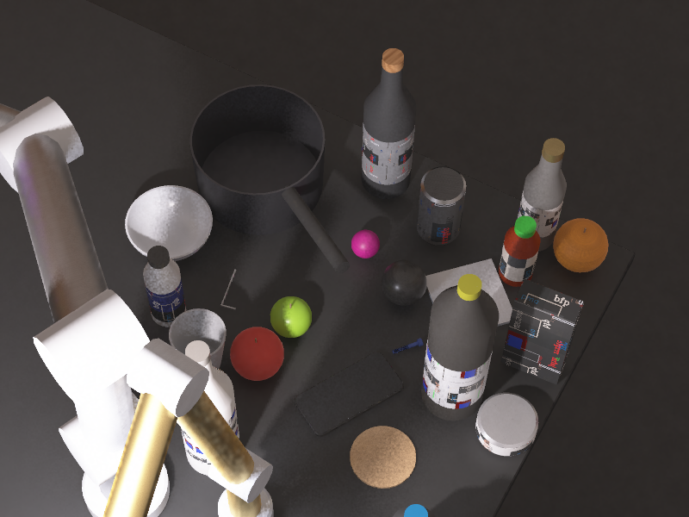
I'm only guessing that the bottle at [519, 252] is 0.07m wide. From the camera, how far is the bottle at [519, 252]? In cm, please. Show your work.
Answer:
True size ~ 4.9 cm
Edges: (503, 247), (537, 254)
Size in the image = sqrt((537 - 503)**2 + (254 - 247)**2) = 35 px
Focal length ~ 1490 px
Depth = focal length * true size / size in the image = 1490 * 4.9 / 35 = 208.6 cm
